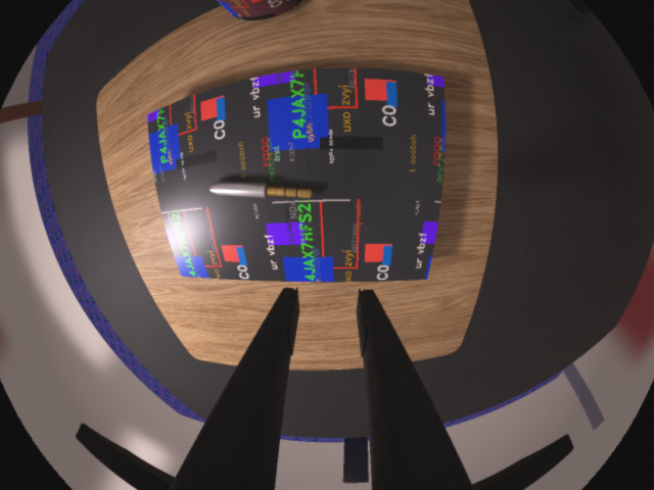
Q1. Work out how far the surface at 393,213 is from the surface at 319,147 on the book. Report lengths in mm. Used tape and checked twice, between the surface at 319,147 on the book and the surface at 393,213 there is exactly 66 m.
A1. Roughly 66 millimetres. The 66 m figure must have the wrong number or unit.

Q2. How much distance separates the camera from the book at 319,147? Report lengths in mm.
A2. Maybe 127 millimetres.

